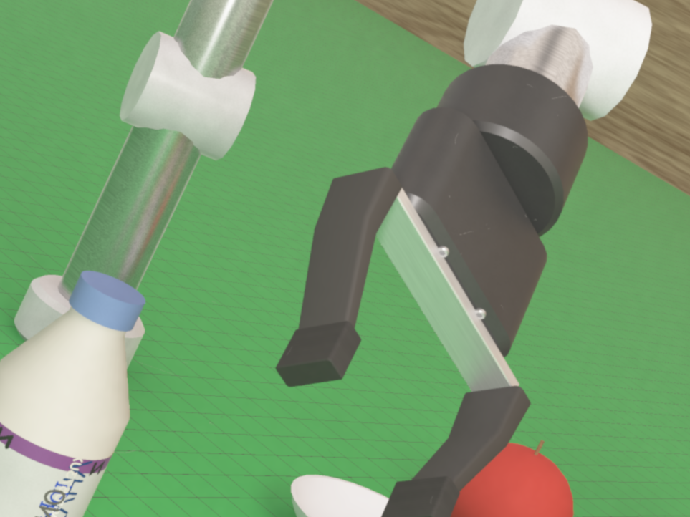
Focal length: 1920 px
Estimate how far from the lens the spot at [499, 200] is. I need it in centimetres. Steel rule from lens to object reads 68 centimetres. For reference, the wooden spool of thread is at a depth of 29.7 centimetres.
68
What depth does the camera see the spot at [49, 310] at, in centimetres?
102.8
